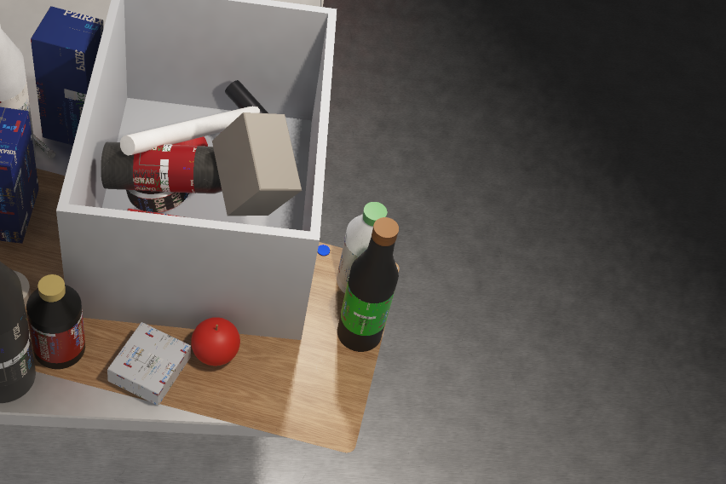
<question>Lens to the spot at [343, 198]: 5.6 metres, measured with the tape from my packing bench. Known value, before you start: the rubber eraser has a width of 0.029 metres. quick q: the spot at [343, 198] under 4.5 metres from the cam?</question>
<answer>no</answer>
